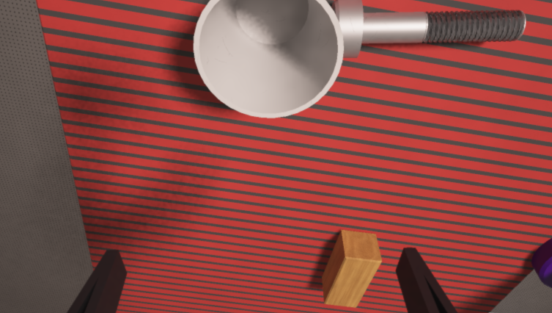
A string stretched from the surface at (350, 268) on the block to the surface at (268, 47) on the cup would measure 24 cm.
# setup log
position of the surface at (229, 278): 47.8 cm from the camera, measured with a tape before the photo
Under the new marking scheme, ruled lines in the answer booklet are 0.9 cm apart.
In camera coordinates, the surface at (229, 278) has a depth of 47.8 cm.
